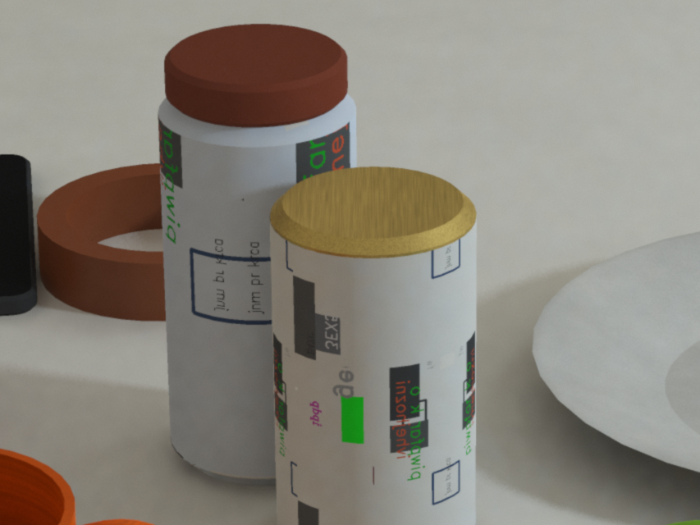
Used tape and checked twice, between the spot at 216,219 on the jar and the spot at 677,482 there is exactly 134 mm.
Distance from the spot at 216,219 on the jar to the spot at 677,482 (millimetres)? Straight line: 134 mm.
